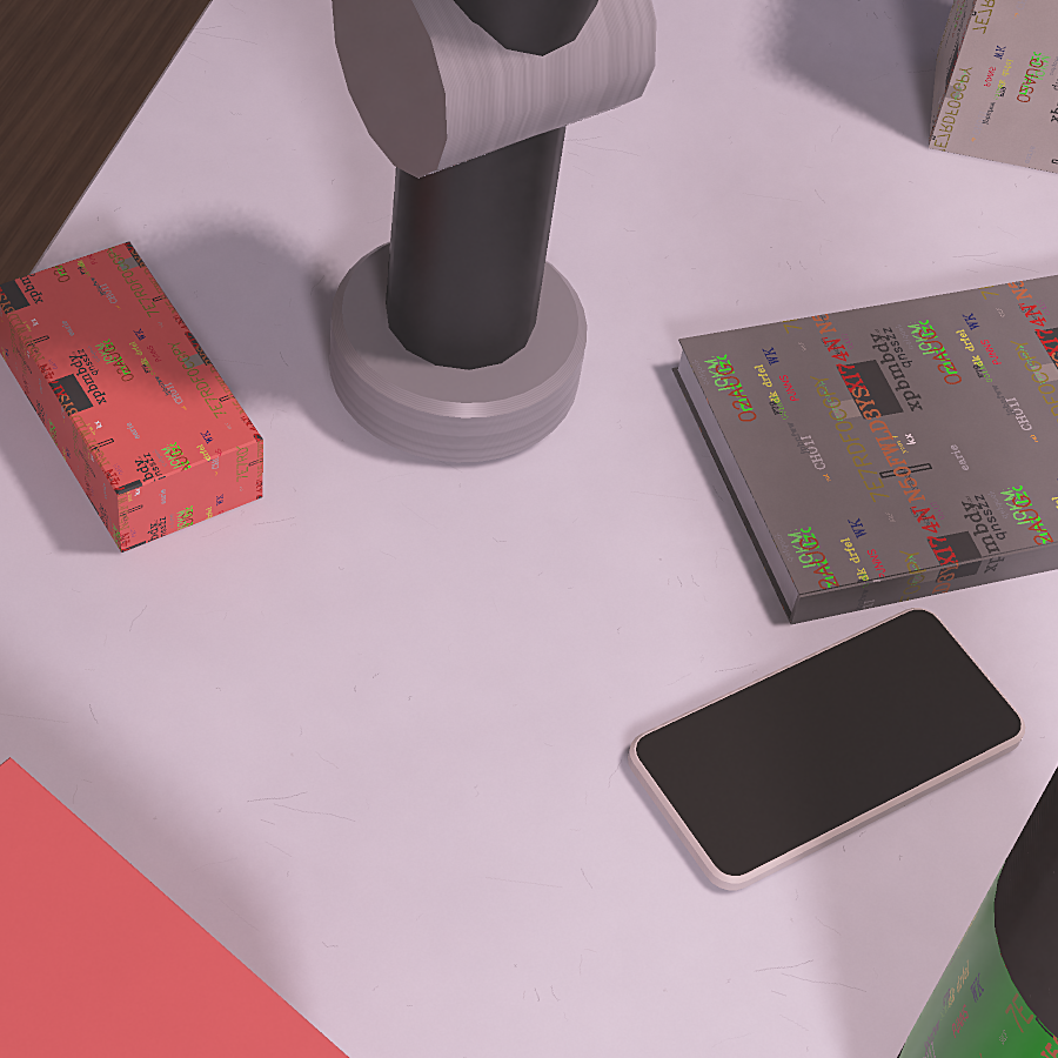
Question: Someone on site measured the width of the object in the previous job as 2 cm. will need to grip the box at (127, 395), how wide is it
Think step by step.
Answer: Depth ≈ 84.9 cm
Edge pixels: (52, 437), (200, 347)
Apparent size = √((200 − 52)² + (437 − 347)²) = 173 px
Focal length ≈ 2210 px
Real size = depth × apparent size ÷ focal length = 84.9 × 173 ÷ 2210 = 6.6 cm
